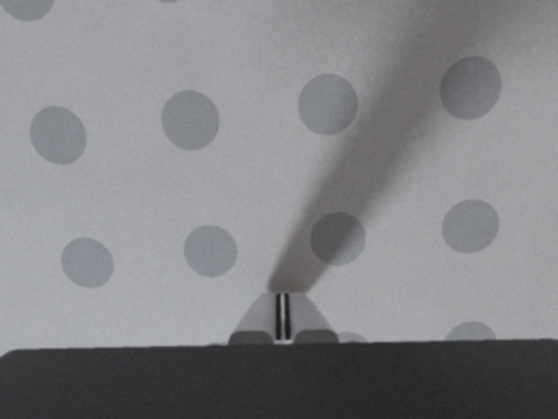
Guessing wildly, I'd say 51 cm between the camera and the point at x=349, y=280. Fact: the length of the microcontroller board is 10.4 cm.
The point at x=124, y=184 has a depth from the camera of 14.2 cm.
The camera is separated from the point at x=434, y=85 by 13.1 cm.
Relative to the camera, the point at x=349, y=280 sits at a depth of 14.8 cm.
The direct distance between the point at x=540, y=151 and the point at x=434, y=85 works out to 5 cm.
